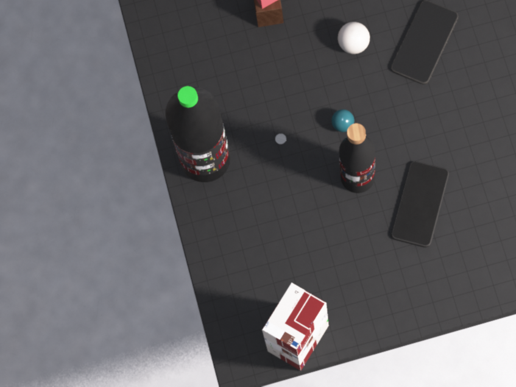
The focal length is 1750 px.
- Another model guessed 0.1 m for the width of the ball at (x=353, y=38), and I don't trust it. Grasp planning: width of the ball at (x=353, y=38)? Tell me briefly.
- The true width of the ball at (x=353, y=38) is 0.05 m.
